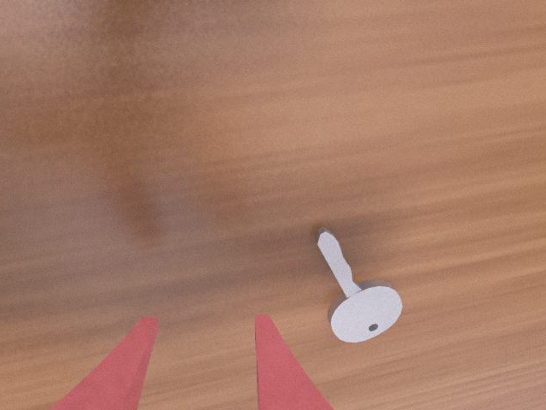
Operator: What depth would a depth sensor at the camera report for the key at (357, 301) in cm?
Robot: 14.1
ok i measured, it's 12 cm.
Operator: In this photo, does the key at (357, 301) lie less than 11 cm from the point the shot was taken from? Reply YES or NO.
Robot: NO
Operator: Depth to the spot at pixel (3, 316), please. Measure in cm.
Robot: 9.5
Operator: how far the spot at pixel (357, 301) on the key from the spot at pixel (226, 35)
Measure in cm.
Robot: 8.3
